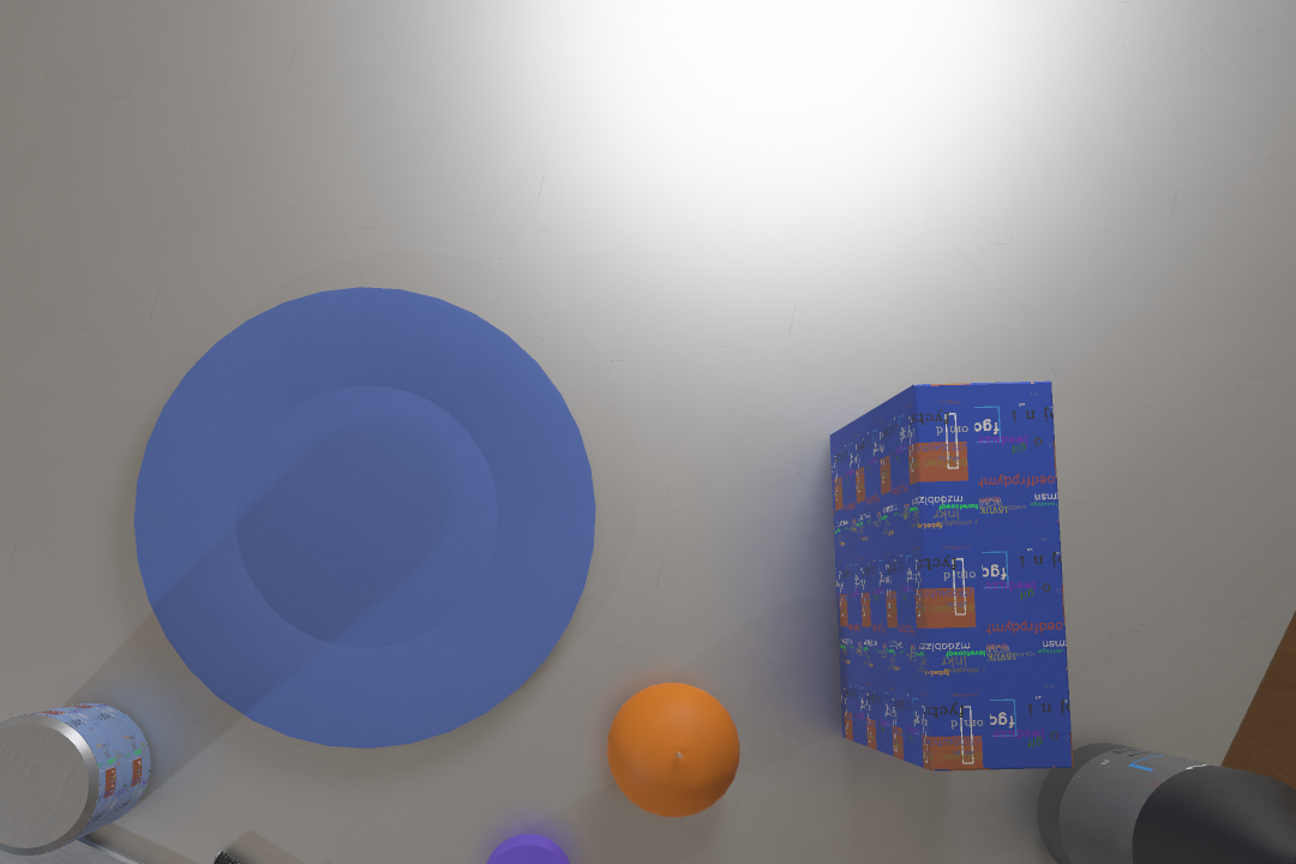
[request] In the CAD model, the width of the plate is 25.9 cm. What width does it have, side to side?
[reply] 25.9 cm
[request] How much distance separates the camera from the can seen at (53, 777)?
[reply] roughly 86.5 cm
